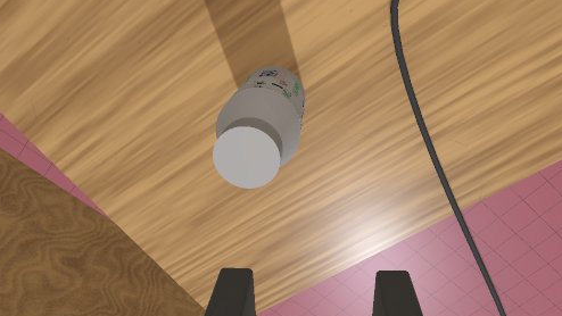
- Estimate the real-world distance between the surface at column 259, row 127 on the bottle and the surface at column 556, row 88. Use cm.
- approximately 21.4 centimeters
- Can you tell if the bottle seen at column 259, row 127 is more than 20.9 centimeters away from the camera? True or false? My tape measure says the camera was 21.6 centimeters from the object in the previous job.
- false
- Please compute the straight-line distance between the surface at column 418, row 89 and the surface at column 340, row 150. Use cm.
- approximately 6.9 centimeters
